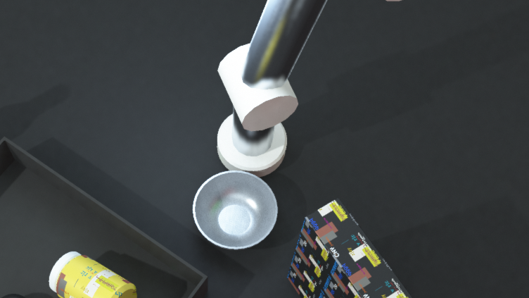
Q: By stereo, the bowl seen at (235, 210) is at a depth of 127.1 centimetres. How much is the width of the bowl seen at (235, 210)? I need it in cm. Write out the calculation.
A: Distance from the camera ≈ 127.1 cm, as given
Edges: (206, 181), (263, 238)
Size in pixels = √((263 - 206)² + (238 - 181)²) = 81 px
Focal length ≈ 780 px
Physical size = distance from the camera × size in pixels / focal length = 127.1 × 81 / 780 = 13.2 cm
